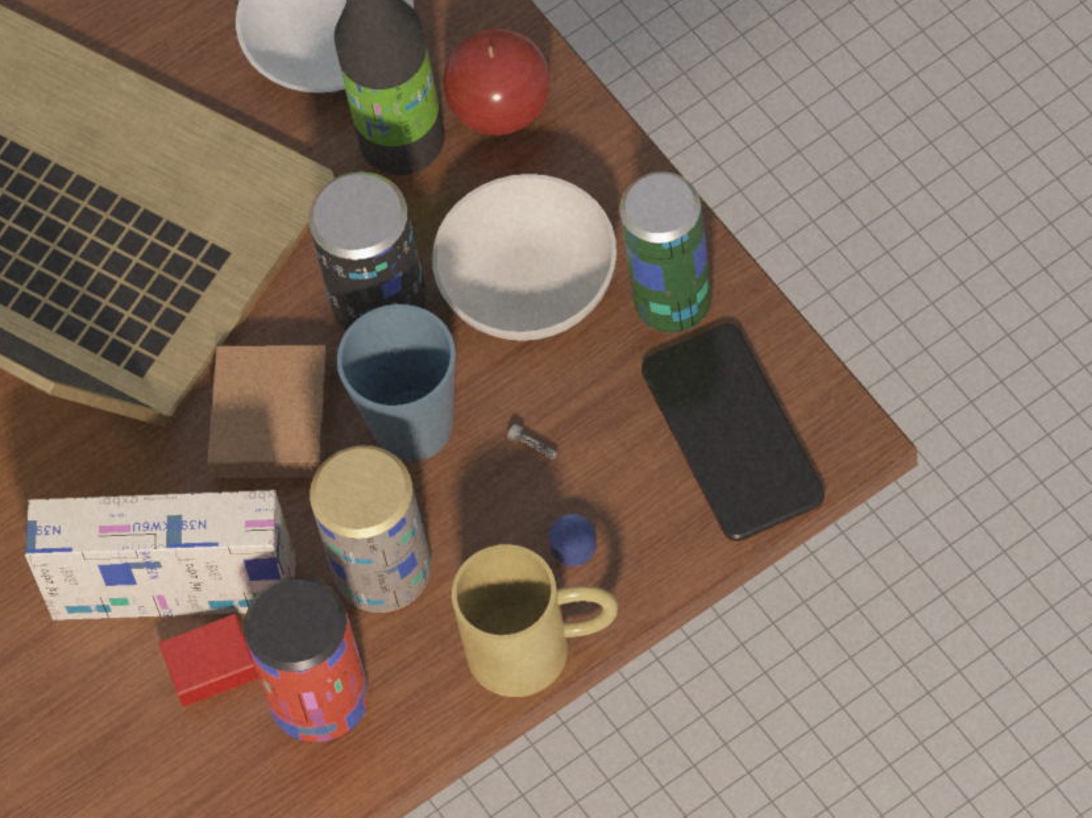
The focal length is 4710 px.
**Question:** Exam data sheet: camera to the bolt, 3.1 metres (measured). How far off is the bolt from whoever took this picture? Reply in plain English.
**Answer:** No need to estimate: it's 3.1 metres.

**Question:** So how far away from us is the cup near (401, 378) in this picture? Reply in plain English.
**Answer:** 3.12 metres.

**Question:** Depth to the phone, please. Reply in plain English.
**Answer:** That's 3.09 metres.

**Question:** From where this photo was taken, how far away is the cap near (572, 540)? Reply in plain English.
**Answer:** The camera is 3.05 metres from the cap near (572, 540).

